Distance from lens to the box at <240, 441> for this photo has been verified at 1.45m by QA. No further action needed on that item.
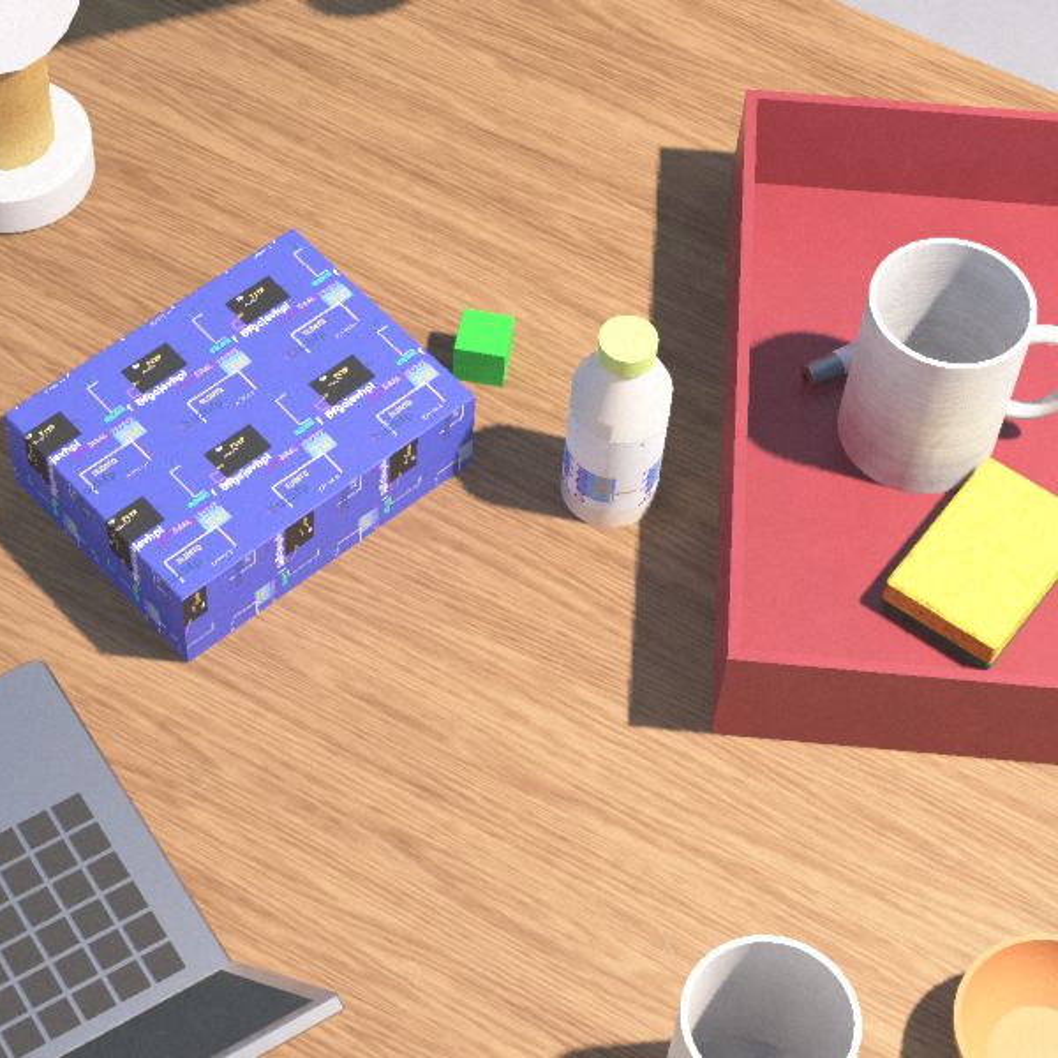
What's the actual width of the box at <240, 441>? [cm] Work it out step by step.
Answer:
Depth ≈ 145.0 cm (your figure)
Edges: (82, 548), (397, 325)
Apparent size = √((397 - 82)² + (548 - 325)²) = 386 px
Focal length ≈ 2710 px
Physical size = depth · apparent size / focal length = 145.0 · 386 / 2710 = 20.7 cm
